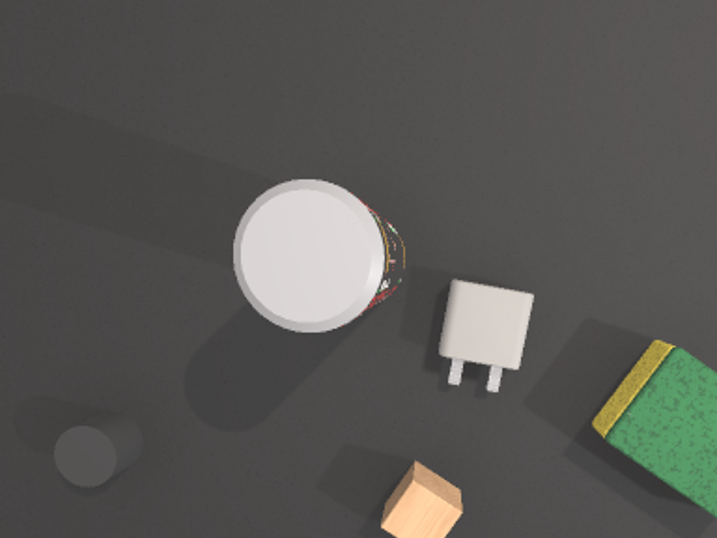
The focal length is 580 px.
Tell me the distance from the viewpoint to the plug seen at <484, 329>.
30.4 centimeters.

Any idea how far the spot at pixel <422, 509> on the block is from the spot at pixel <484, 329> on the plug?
10.3 centimeters.

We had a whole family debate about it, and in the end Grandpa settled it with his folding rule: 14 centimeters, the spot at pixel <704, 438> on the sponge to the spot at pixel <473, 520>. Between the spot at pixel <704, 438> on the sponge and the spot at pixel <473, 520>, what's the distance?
14 centimeters.

